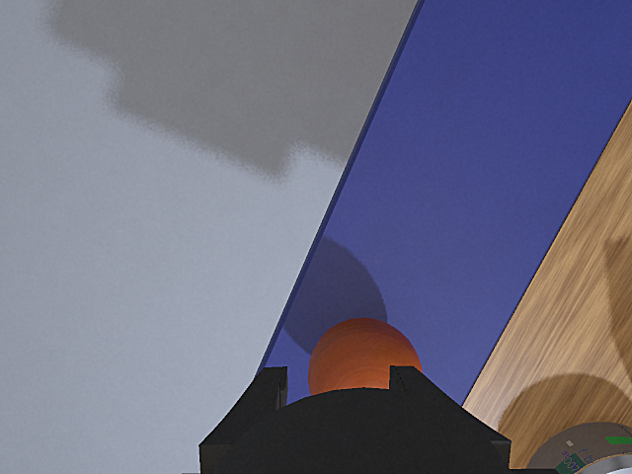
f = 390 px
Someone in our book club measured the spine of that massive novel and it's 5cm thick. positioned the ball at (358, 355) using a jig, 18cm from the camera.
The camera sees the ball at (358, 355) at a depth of 18cm.
